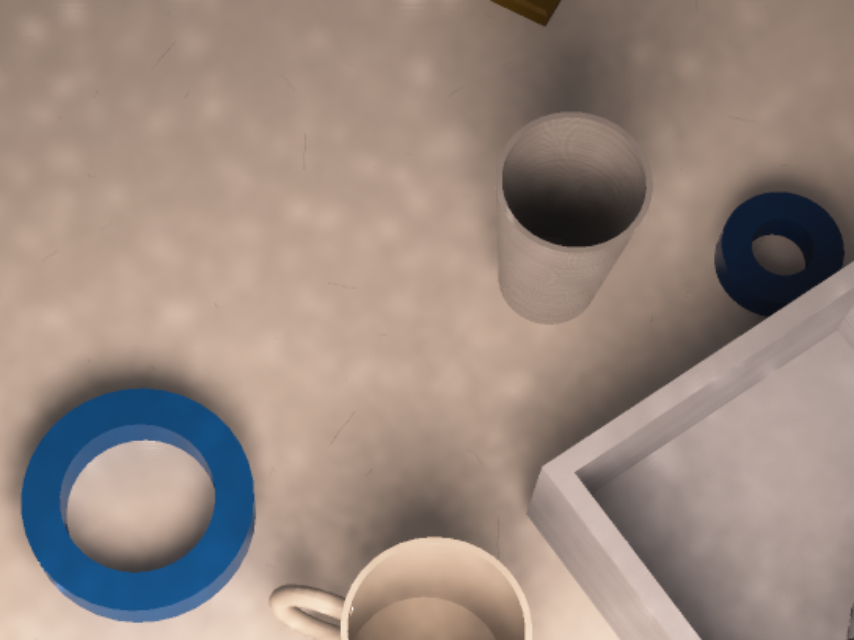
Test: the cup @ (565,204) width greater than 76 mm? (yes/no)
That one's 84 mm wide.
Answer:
yes
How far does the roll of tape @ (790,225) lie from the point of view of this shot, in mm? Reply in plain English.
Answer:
Relative to the camera, the roll of tape @ (790,225) sits at a depth of 1137 mm.
